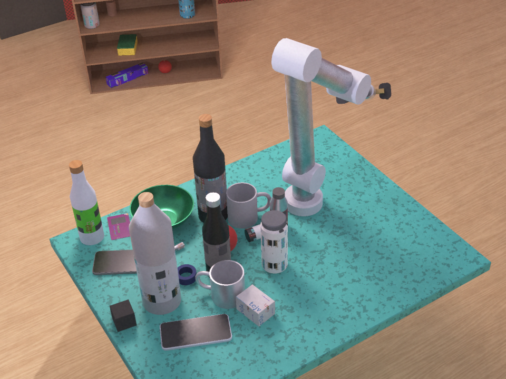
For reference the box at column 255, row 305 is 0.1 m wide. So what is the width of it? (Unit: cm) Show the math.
Actual span = 10.0 cm (given)
Answer: 10.0 cm
